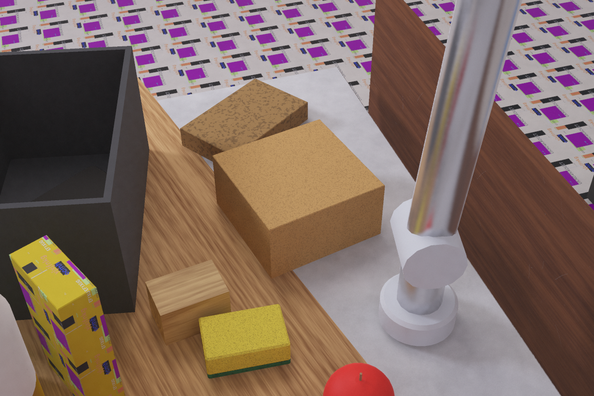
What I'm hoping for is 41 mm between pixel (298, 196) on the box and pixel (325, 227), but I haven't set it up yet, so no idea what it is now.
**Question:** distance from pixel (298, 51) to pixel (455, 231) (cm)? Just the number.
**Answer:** 219.9

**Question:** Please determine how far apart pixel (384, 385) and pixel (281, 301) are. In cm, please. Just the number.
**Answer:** 19.4

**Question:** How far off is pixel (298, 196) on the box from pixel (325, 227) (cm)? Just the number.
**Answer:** 4.9

